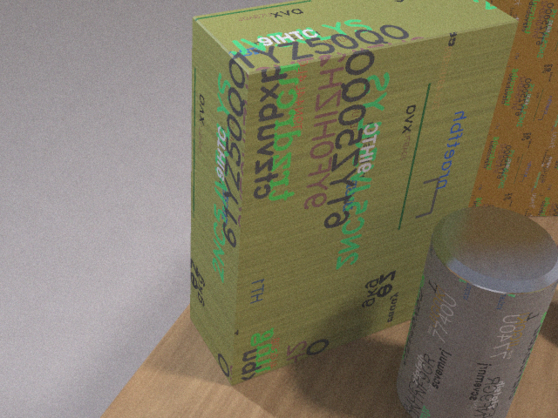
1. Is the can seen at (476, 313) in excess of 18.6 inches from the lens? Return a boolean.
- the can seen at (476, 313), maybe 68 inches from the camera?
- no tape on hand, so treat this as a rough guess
False
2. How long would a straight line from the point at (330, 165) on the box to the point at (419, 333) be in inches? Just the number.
4.1
